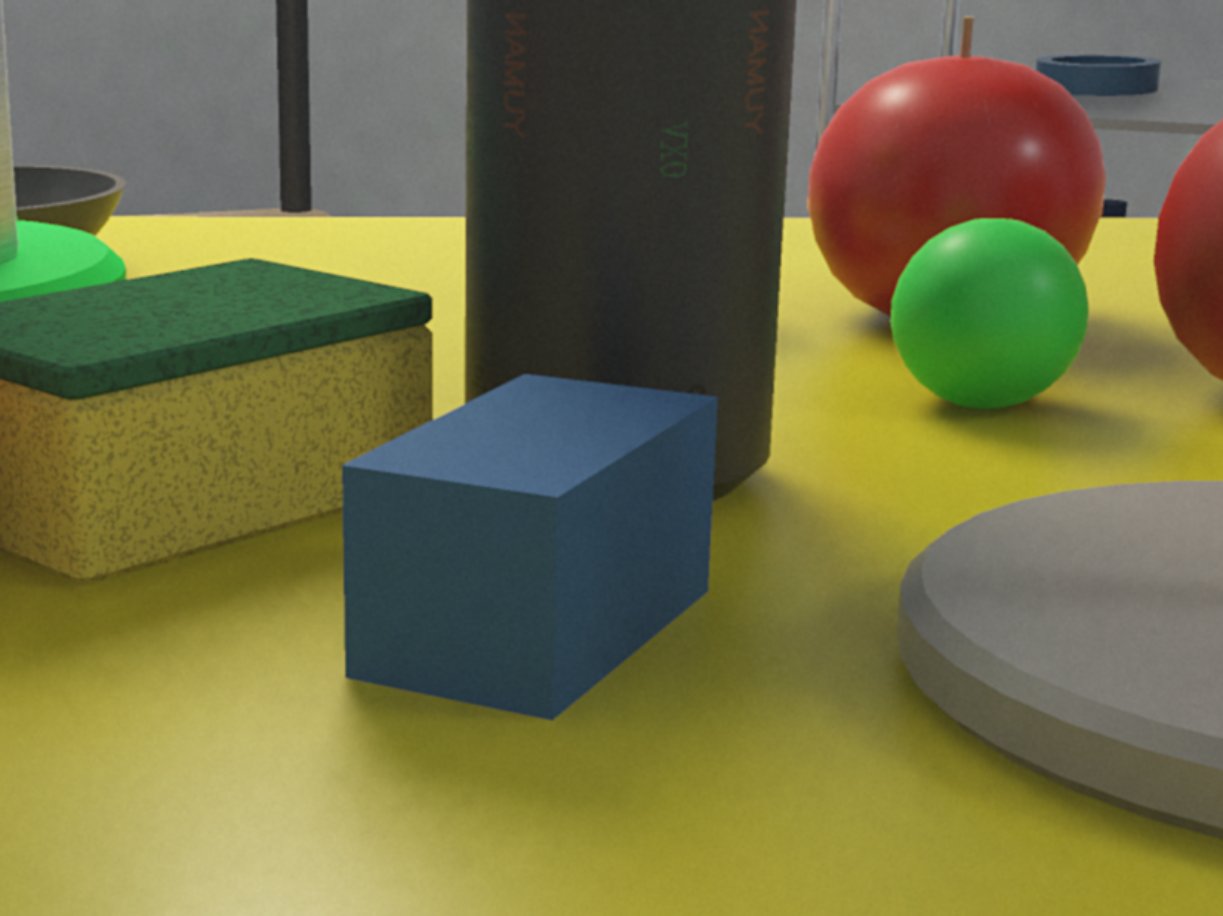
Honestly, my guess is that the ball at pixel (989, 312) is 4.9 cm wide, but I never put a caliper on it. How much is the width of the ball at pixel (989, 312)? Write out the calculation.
Depth ≈ 46.6 cm
Endpoints: (892, 313), (1087, 313)
Span in the image = 1087 - 892 = 195 px
Focal length ≈ 2100 px
Physical span = depth * span in the image / focal length = 46.6 * 195 / 2100 = 4.3 cm
